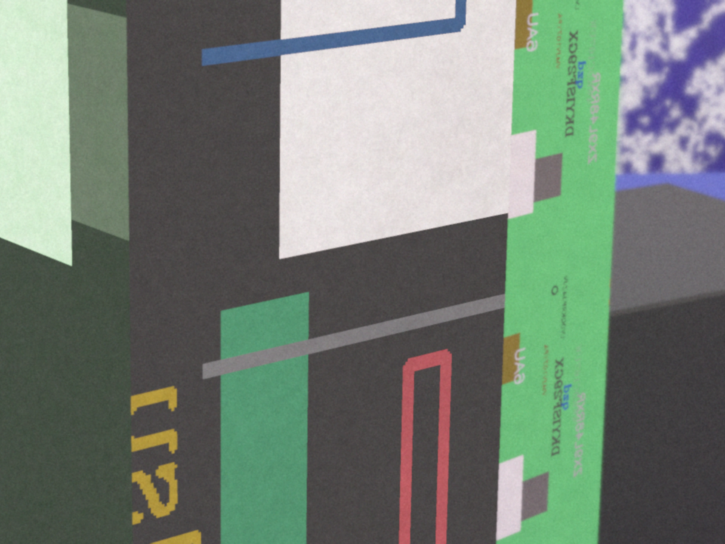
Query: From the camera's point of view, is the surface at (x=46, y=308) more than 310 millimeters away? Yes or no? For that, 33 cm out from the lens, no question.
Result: yes
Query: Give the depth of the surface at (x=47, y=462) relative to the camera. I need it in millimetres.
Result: 337 millimeters
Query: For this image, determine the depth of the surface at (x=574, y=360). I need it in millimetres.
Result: 512 millimeters
